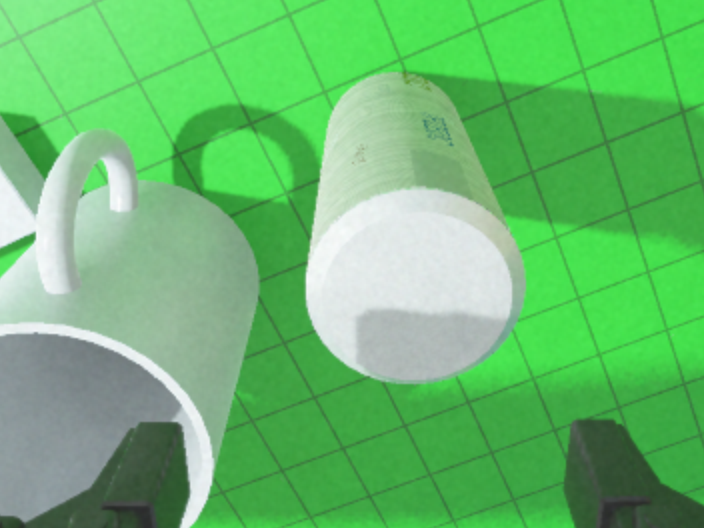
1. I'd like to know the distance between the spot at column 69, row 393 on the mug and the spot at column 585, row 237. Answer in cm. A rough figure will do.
22
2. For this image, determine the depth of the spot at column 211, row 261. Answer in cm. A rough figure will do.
28
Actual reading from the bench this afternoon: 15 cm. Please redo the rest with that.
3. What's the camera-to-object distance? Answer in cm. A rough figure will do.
15
